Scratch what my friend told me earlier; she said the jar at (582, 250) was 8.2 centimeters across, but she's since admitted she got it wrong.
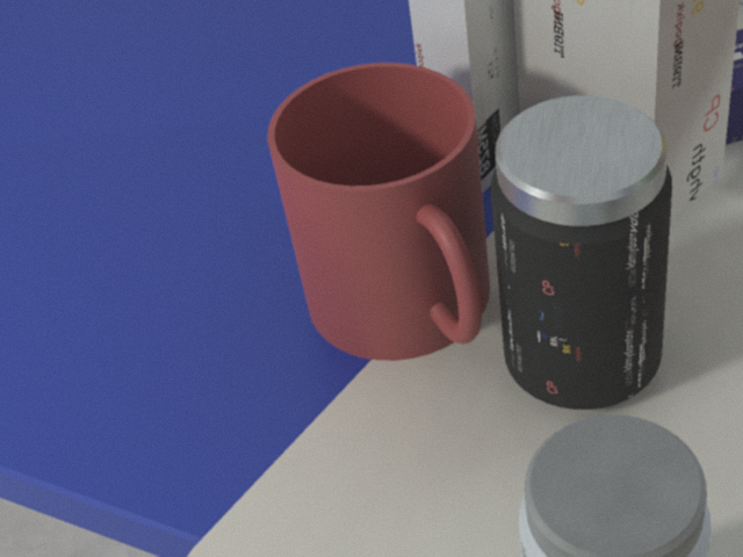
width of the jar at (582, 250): 7 centimeters
